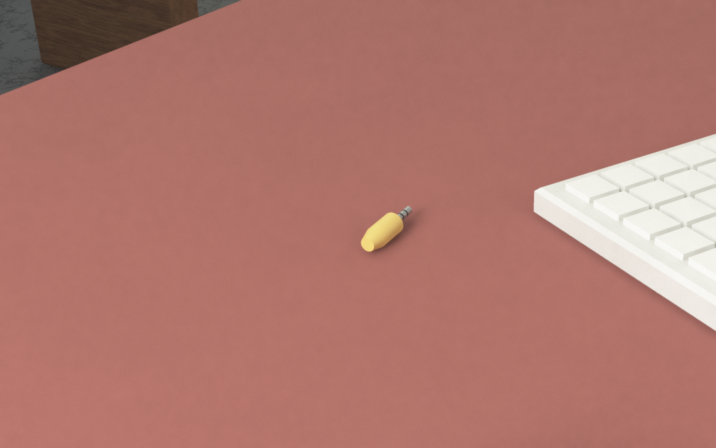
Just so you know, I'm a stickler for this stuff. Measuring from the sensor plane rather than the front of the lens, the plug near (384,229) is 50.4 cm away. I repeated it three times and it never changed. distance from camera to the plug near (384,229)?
50.4 cm
